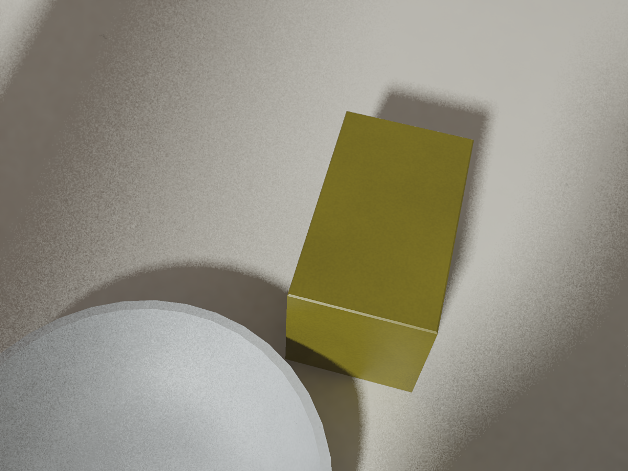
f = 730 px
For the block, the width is 4.3 centimetres.
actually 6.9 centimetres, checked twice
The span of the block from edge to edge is 6.9 centimetres.
